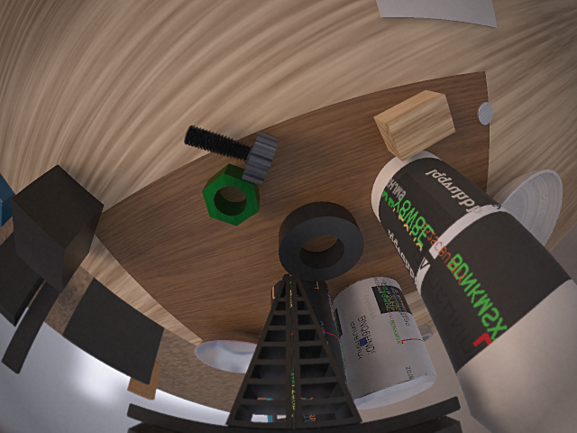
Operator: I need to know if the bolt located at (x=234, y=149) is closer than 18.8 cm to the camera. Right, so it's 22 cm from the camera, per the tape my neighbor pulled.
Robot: No.
